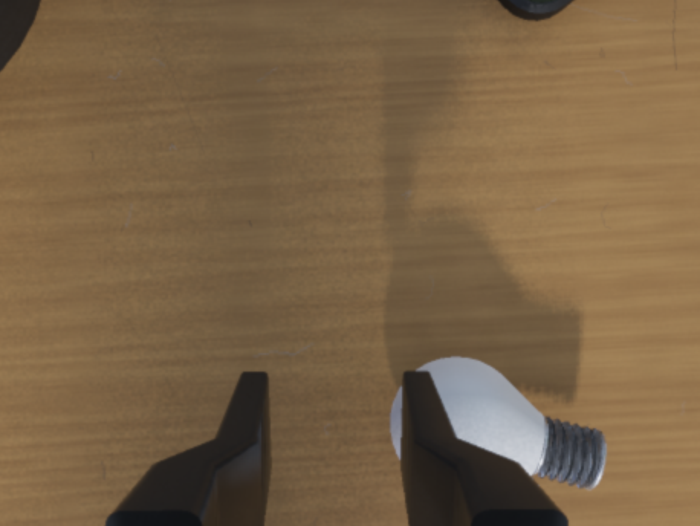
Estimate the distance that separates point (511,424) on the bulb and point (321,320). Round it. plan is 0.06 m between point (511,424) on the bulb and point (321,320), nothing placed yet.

0.05 m

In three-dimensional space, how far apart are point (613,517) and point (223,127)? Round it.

0.14 m

